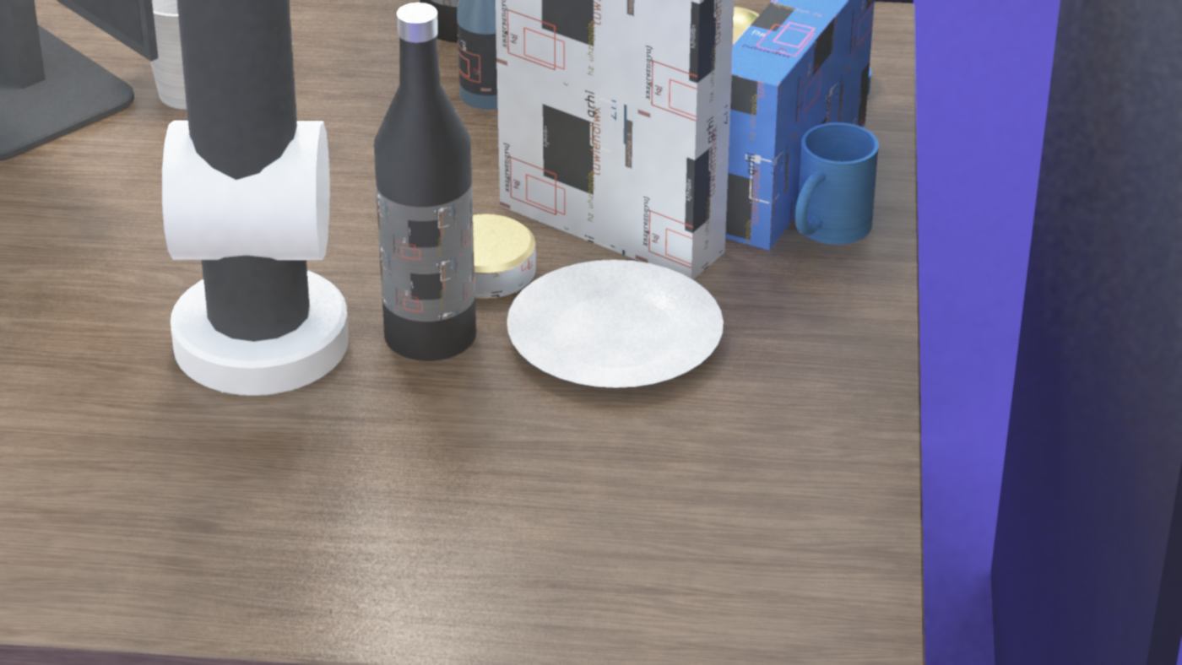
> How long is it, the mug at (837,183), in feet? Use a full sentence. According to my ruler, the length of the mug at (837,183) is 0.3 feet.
The span of the mug at (837,183) along its longest direction is 0.3 feet.
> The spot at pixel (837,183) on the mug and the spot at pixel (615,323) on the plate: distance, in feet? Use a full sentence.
Measured in 3D, the distance from the spot at pixel (837,183) on the mug to the spot at pixel (615,323) on the plate is 0.7 feet.
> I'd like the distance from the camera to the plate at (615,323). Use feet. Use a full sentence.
The distance from the camera to the plate at (615,323) is 6.3 feet.
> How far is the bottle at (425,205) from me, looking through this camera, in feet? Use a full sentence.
Seen from the camera, the bottle at (425,205) lies at a depth of 5.9 feet.
